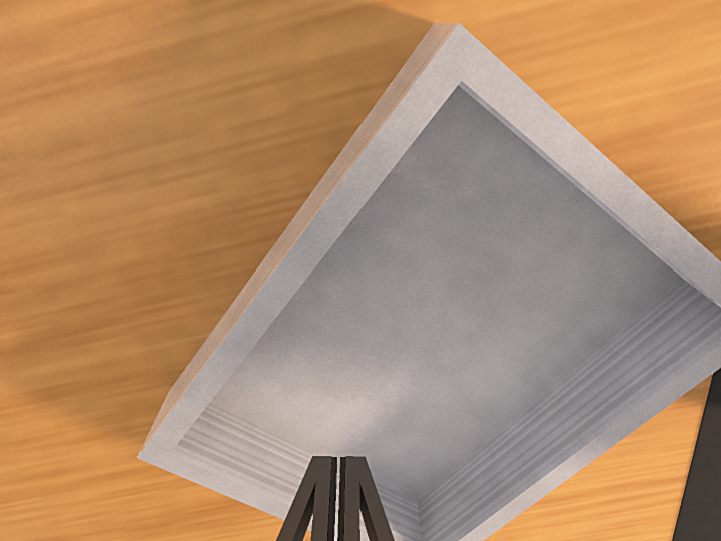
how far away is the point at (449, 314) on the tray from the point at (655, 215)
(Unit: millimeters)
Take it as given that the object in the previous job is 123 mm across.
Around 65 mm
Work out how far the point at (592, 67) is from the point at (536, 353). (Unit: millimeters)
Around 91 mm
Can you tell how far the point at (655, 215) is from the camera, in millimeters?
Around 110 mm
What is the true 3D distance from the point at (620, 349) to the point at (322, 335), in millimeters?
Around 98 mm
